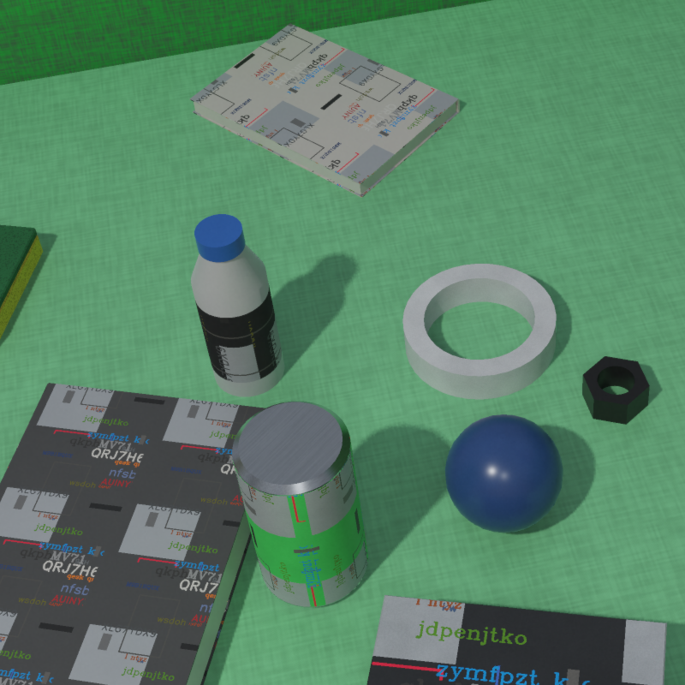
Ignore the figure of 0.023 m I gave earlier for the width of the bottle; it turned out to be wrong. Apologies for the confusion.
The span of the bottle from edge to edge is 0.047 m.
